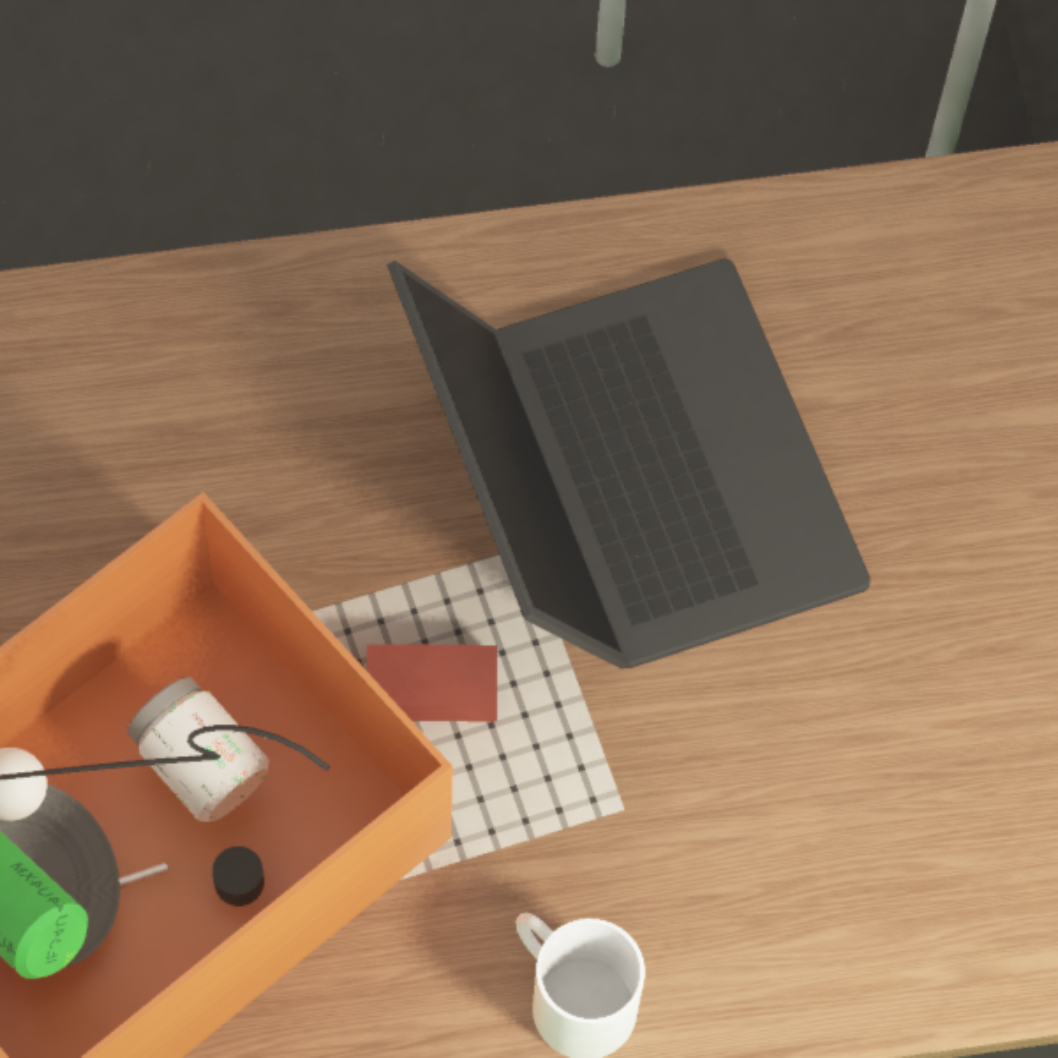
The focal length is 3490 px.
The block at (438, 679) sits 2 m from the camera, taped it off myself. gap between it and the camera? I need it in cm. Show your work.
Depth ≈ 200.0 cm (from the question)
So the depth is 200.0 cm.
